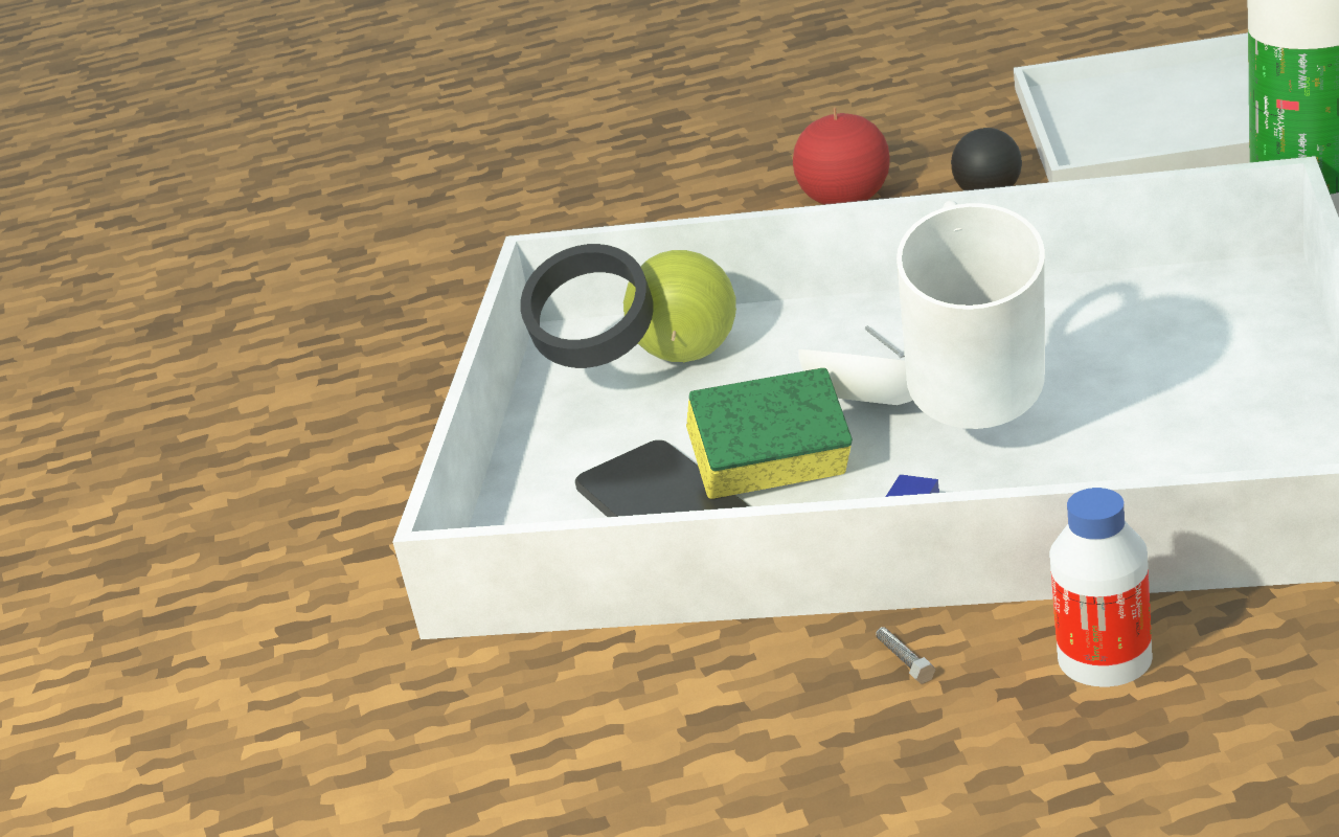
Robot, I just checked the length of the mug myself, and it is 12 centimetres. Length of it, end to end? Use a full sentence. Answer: The longest visible dimension of the mug is 12 centimetres.
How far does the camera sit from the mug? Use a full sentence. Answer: The mug is at a depth of 103.9 centimetres.
